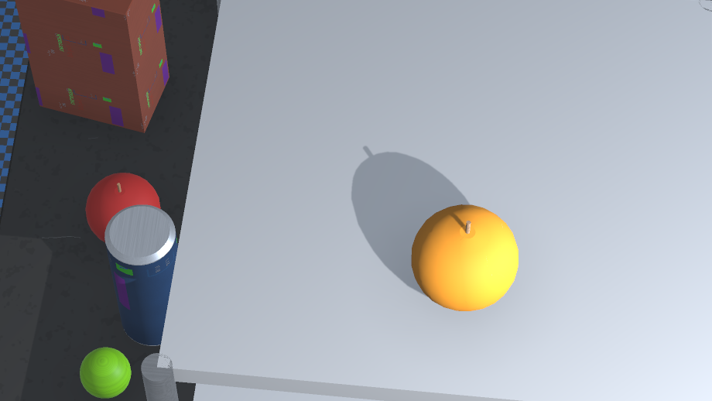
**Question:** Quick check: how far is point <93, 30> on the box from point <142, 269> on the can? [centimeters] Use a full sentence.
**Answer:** Going straight from point <93, 30> on the box to point <142, 269> on the can covers 22.4 cm.

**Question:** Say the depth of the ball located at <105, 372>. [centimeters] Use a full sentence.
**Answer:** The z-distance from the camera to the ball located at <105, 372> is 142.3 cm.

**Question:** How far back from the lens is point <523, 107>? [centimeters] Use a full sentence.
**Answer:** The range from the camera to point <523, 107> is 116.5 cm.

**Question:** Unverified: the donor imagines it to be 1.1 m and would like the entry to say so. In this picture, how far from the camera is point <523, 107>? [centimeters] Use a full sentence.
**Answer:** The depth of point <523, 107> is 116.5 cm.

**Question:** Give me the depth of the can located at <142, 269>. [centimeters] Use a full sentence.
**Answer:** The camera is separated from the can located at <142, 269> by 137.3 cm.

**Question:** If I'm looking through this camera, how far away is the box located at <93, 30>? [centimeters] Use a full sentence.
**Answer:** The scene depth at the box located at <93, 30> is 148.4 cm.

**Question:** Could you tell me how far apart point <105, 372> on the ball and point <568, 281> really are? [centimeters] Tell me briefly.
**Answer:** Straight-line distance, point <105, 372> on the ball to point <568, 281>: 46.3 cm.

